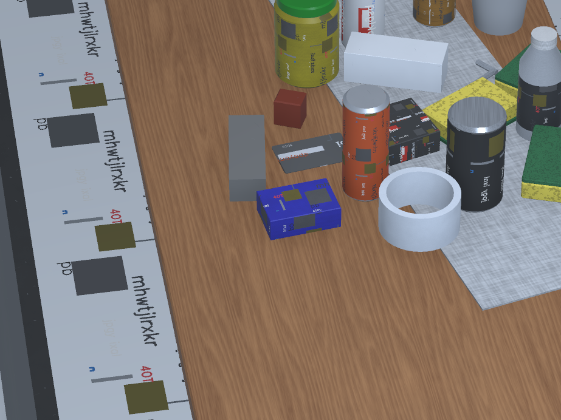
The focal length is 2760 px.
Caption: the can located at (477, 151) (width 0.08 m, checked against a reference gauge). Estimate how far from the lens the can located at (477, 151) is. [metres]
3.77 m
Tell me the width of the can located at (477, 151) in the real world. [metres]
0.08 m
